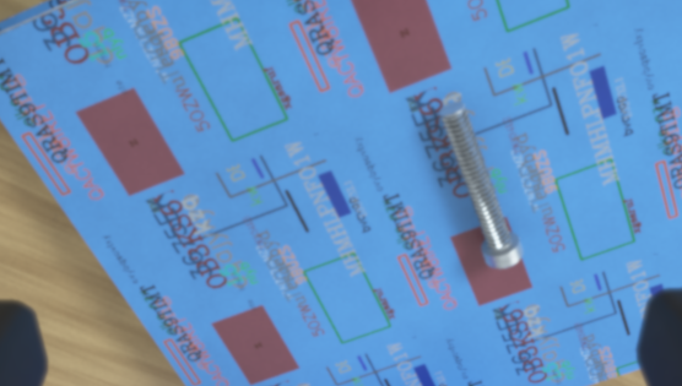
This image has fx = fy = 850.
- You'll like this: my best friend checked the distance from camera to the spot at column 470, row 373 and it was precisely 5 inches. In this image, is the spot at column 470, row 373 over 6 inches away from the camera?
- No
